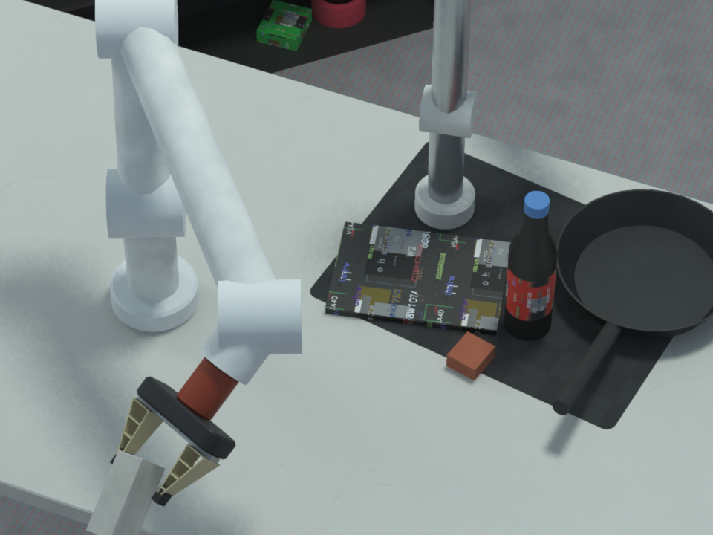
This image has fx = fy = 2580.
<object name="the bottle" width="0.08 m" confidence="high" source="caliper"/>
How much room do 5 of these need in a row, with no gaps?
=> Going by the figure you gave, it's 0.4 m.
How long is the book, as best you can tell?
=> 0.3 m end to end.
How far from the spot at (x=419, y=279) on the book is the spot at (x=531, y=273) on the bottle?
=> Straight line: 0.28 m.
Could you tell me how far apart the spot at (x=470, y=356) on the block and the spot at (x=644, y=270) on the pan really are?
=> It comes to 0.38 m.
